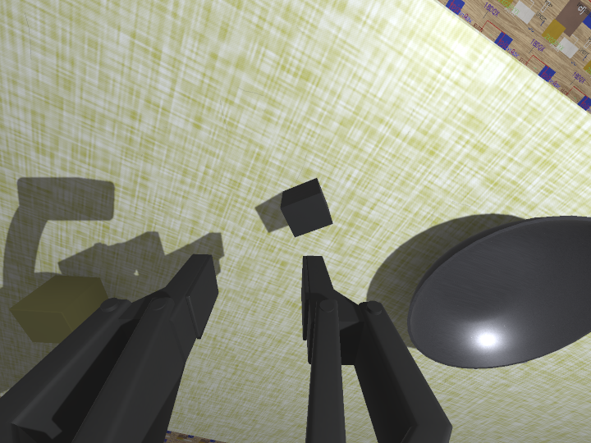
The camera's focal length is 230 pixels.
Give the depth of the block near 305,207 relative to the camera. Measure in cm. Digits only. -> 16.7
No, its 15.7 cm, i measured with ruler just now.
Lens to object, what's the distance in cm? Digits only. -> 15.7
